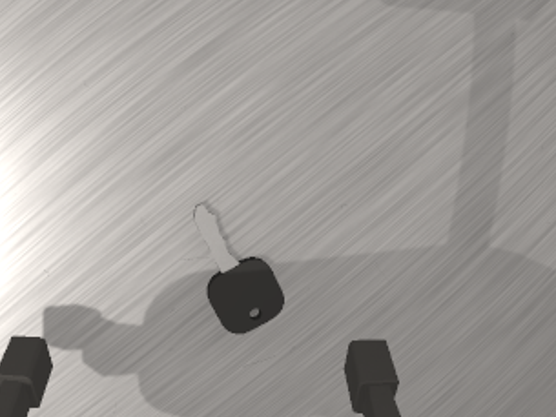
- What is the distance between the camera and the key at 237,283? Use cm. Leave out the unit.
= 16.8
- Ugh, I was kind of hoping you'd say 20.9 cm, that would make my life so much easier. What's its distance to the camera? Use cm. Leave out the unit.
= 16.8
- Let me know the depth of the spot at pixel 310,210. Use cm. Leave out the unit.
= 17.4
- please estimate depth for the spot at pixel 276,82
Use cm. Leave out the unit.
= 16.3
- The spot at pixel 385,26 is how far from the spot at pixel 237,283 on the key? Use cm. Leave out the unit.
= 9.6
